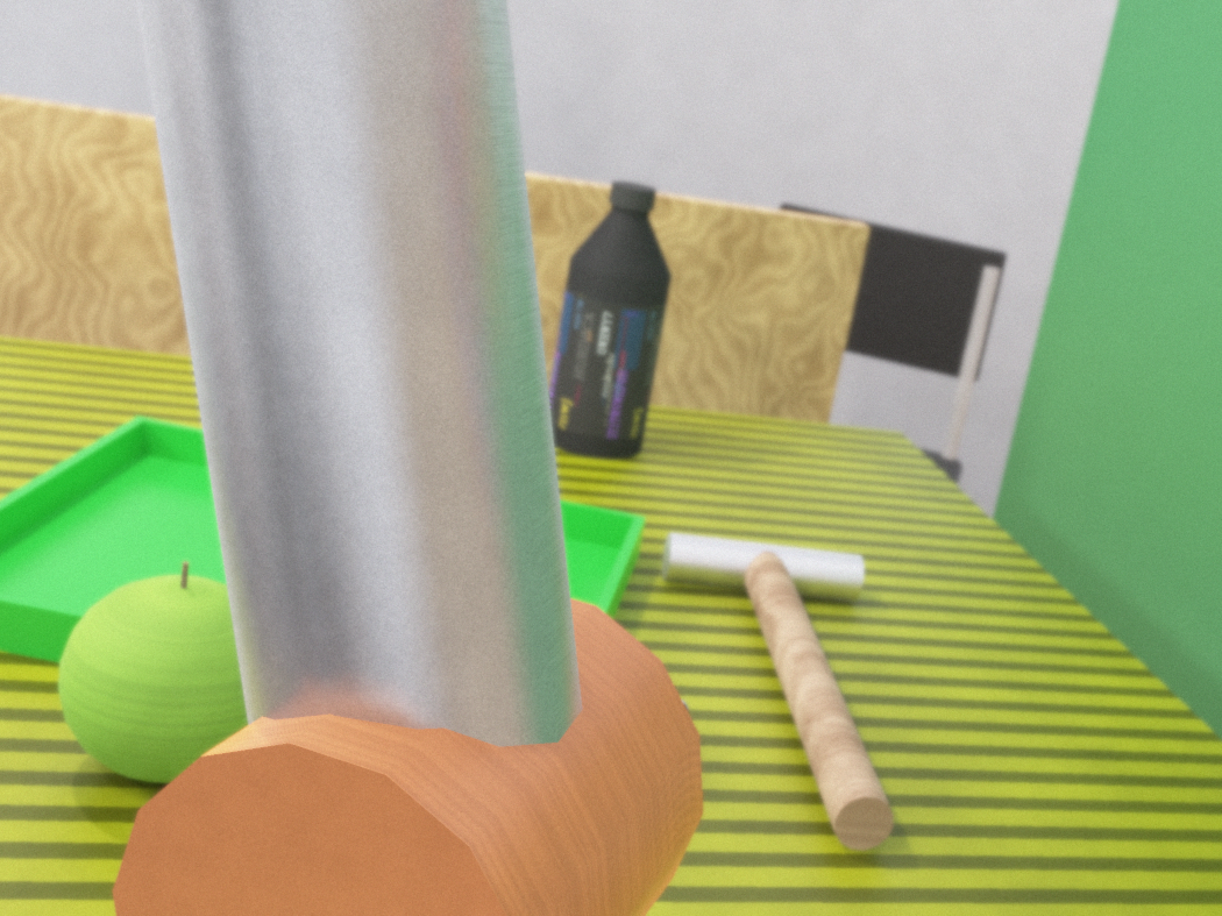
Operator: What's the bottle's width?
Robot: 6.7 cm
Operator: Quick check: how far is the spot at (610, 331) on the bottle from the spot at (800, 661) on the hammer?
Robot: 35.5 cm
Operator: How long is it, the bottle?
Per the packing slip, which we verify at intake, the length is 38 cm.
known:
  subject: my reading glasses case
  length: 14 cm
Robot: 38 cm
